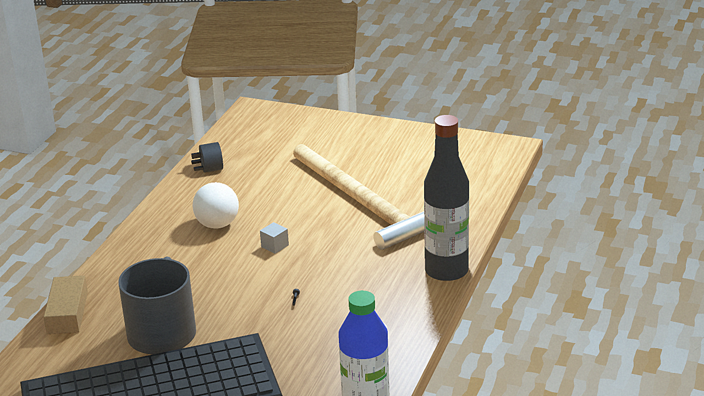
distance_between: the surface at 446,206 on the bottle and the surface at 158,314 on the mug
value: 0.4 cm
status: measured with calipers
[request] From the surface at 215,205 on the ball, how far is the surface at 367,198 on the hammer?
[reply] ~0.22 meters
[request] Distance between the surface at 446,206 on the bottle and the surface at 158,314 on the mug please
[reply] I think there's been a mix-up: it looks like 0.4 meters, not 0.4 cm.
